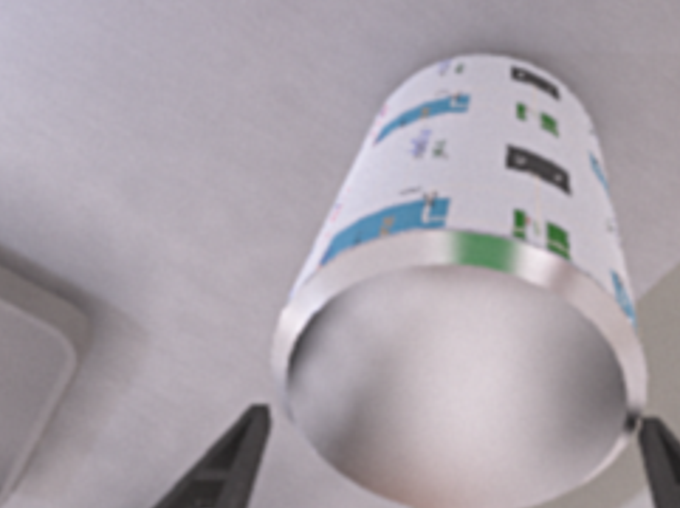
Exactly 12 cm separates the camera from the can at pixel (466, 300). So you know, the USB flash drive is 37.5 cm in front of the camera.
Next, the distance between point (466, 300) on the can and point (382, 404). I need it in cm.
I get 3.2 cm.
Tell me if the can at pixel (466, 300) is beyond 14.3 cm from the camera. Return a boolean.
false
